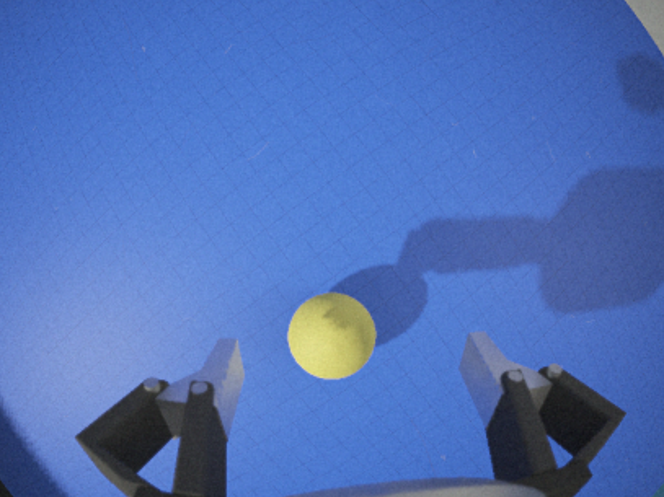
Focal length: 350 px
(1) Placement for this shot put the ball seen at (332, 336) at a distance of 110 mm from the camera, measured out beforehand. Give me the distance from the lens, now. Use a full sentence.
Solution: The camera depth at the ball seen at (332, 336) is 110 mm.
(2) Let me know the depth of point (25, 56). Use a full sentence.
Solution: Along the camera's viewing axis, point (25, 56) is 135 mm out.
